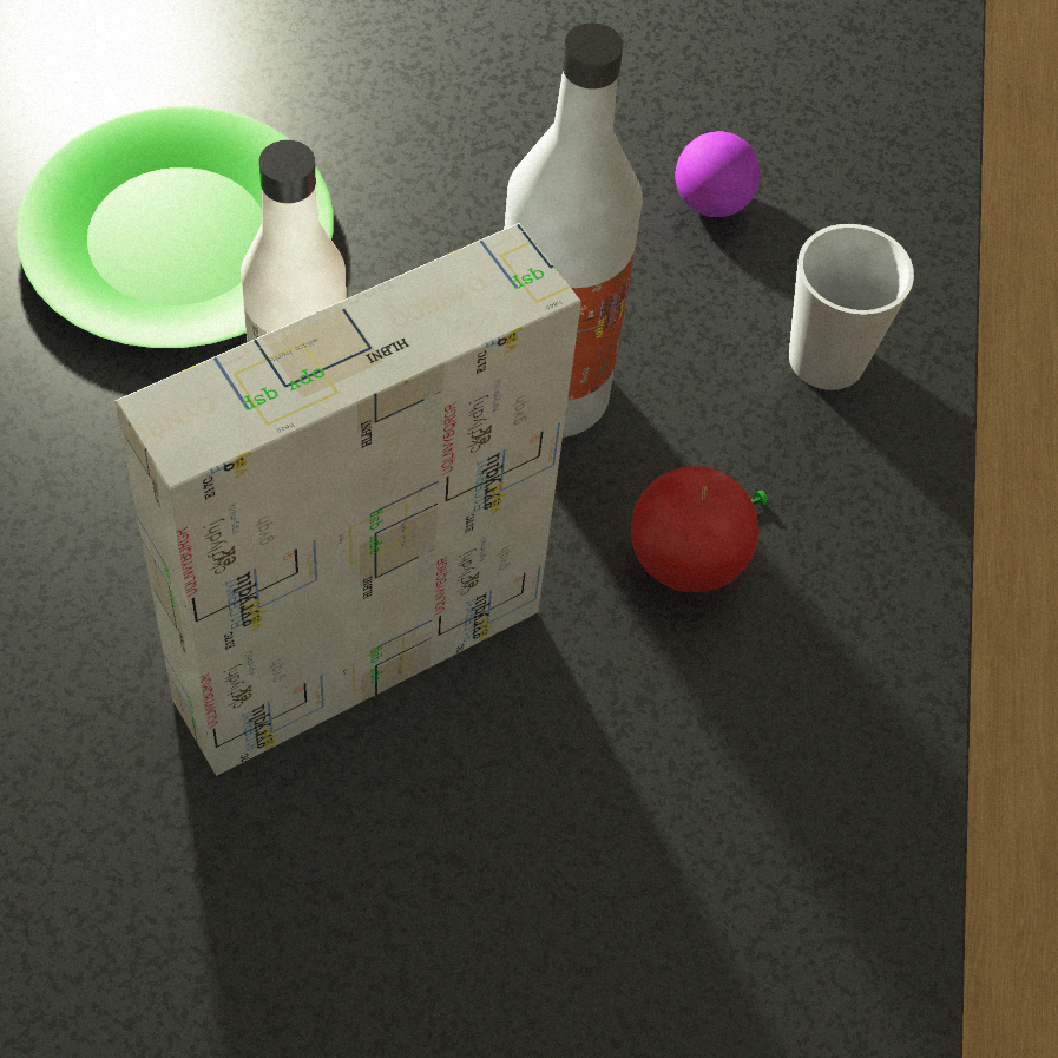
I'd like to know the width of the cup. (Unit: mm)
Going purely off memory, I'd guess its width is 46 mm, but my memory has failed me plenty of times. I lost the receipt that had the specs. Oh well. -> 64
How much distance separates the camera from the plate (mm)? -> 1329
